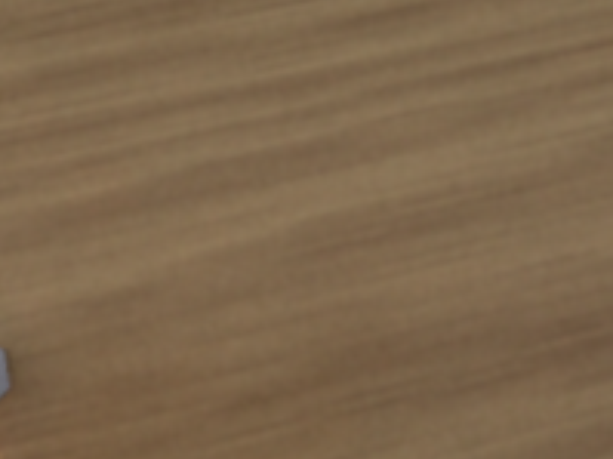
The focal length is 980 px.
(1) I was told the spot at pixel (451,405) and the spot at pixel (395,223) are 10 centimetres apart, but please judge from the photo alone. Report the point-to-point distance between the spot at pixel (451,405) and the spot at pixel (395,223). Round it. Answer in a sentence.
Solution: I get 4 centimetres.
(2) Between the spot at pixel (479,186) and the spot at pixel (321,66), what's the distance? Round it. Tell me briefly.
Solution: Straight line: 4 centimetres.
